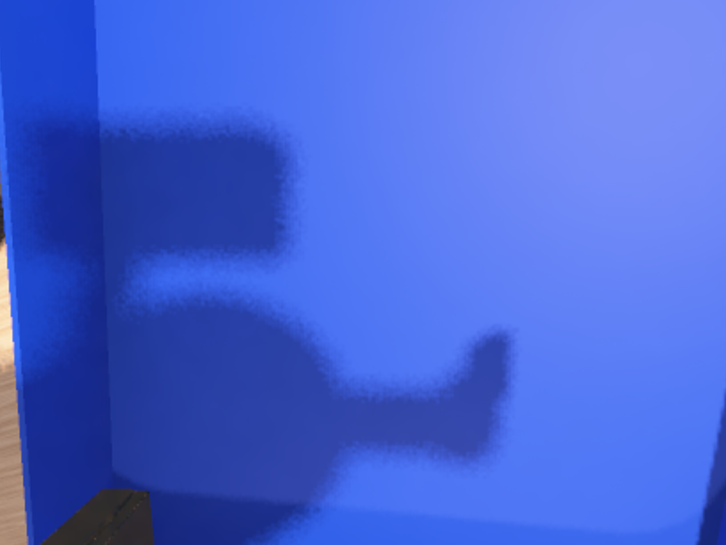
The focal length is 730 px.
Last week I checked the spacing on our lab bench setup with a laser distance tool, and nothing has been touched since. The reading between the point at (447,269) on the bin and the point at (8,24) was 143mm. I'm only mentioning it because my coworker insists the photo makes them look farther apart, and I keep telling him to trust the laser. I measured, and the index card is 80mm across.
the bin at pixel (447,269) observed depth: 248mm
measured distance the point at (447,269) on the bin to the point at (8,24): 143mm
